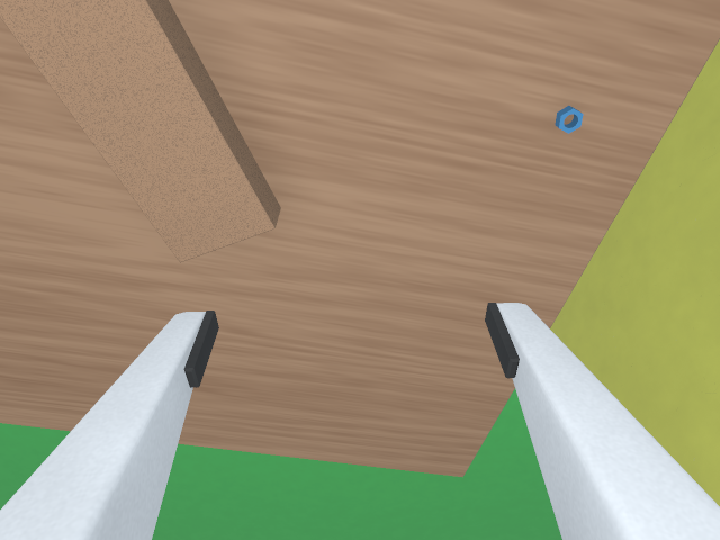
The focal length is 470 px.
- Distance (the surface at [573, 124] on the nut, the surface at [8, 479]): 2864 millimetres
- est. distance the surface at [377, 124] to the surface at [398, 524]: 2620 millimetres
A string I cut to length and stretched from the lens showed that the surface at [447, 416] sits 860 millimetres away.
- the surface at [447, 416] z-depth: 860 millimetres
